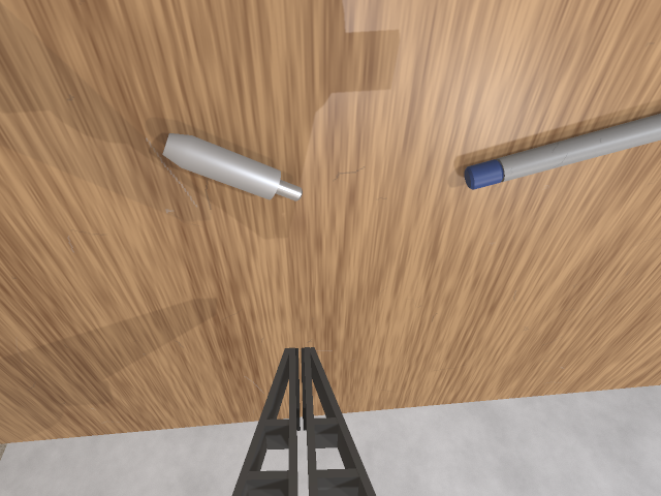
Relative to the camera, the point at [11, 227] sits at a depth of 15.1 centimetres.
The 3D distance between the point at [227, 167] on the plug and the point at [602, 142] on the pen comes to 13.3 centimetres.
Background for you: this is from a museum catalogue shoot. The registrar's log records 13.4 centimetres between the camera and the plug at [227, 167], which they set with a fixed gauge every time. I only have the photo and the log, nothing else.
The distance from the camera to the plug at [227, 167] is 13.4 centimetres.
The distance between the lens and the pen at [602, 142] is 15.2 centimetres.
